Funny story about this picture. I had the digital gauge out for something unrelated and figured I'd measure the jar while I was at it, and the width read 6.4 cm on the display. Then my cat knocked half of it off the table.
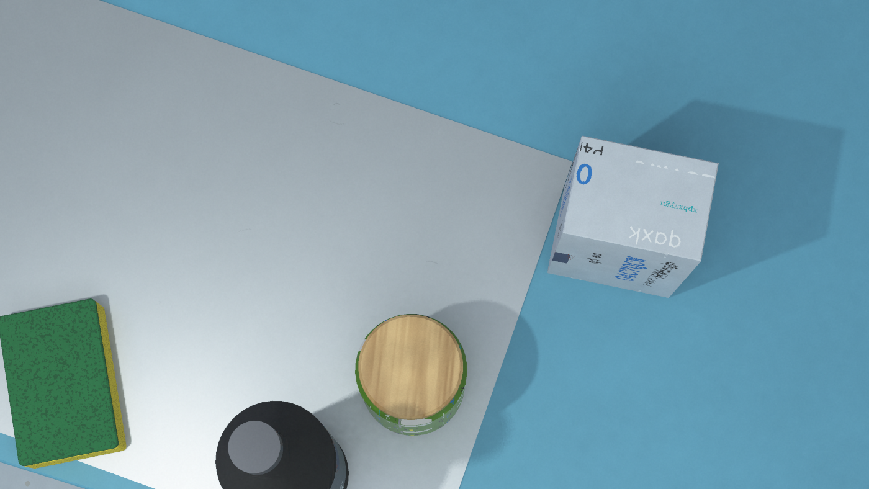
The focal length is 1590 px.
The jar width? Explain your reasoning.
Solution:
Physical span ~ 6.4 cm, as given
No estimate is needed, so the answer is 6.4 cm.
